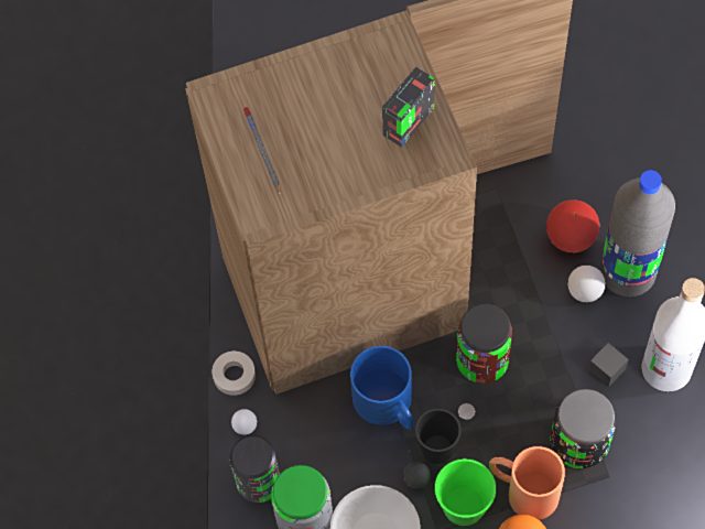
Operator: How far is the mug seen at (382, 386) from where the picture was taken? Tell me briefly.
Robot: About 284 centimetres.
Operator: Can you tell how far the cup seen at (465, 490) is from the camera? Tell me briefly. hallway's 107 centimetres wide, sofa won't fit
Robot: 277 centimetres or so.
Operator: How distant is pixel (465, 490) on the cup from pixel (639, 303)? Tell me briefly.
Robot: Approximately 41 centimetres.
